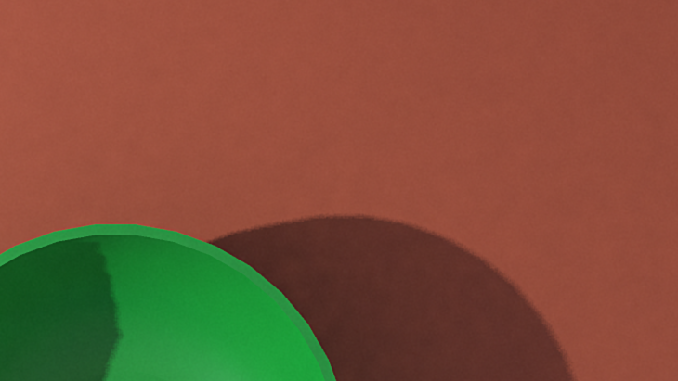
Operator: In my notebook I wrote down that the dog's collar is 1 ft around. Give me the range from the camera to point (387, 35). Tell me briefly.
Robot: Maybe 4.5 ft.
